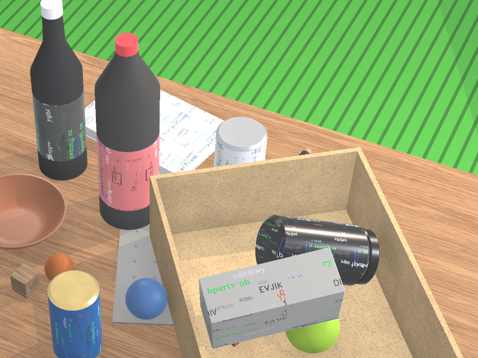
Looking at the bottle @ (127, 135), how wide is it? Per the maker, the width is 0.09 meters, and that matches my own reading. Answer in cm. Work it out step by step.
Real span = 9.0 cm, as given
So the width is 9.0 cm.
